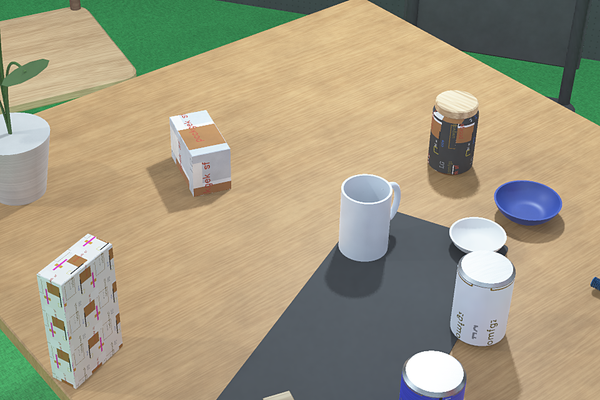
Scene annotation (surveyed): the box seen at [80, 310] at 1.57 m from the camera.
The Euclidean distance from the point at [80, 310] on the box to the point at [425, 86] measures 1.04 m.
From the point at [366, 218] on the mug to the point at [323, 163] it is 0.31 m.
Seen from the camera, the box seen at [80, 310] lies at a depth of 1.57 m.
